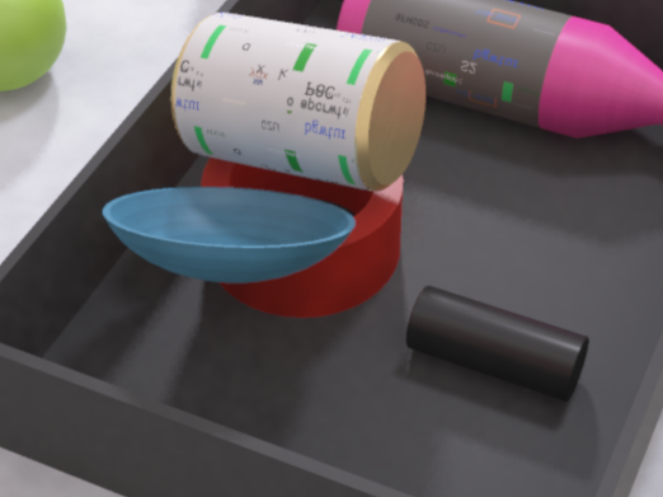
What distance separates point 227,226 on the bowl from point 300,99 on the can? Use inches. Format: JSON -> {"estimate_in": 3.1}
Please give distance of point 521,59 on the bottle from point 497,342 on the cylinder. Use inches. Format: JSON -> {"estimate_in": 7.5}
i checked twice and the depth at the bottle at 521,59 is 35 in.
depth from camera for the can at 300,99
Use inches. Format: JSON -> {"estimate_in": 29.8}
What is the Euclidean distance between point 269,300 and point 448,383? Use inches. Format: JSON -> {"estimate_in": 4.3}
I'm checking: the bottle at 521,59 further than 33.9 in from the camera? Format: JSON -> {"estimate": true}
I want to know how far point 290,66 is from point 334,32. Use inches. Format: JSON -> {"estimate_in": 1.4}
